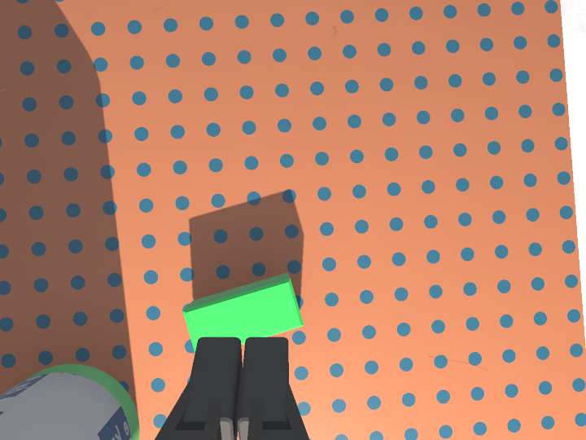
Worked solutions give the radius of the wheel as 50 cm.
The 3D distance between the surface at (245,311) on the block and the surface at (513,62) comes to 19 cm.
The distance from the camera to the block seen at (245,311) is 22 cm.
